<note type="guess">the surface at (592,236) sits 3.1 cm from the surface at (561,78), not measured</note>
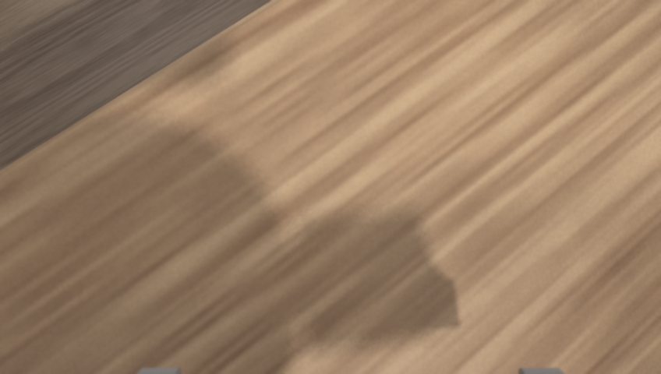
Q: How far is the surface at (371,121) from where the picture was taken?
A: 12.9 cm
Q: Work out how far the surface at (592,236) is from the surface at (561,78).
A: 4.3 cm
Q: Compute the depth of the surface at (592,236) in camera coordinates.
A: 13.7 cm
